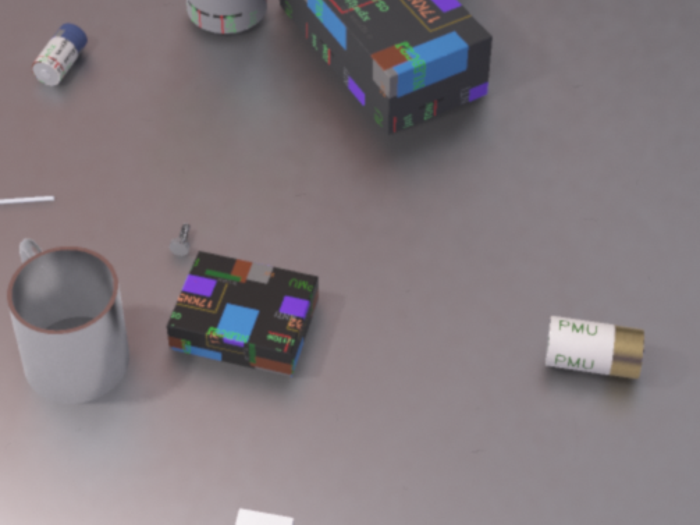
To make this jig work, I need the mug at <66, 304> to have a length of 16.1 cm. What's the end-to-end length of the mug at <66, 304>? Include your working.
Distance from the camera ≈ 100.5 cm
Endpoints: (56, 248), (80, 402)
Size in pixels = sqrt((80 - 56)^2 + (402 - 248)^2) = 156 px
Focal length ≈ 1510 px
Real size = distance from the camera * size in pixels / focal length = 100.5 * 156 / 1510 = 10.4 cm
